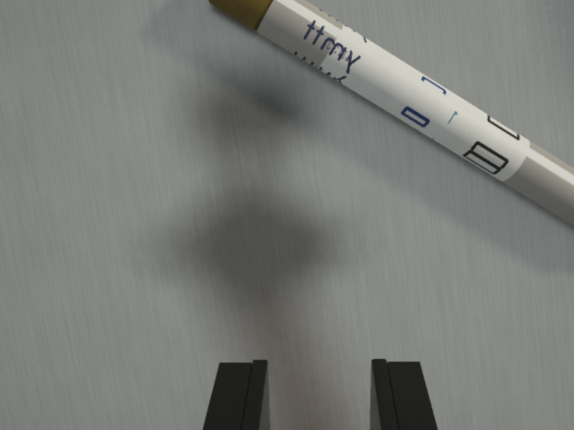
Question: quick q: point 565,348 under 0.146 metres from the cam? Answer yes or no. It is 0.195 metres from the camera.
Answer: No

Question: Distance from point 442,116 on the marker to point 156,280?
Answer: 0.087 metres

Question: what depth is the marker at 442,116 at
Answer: 0.171 metres

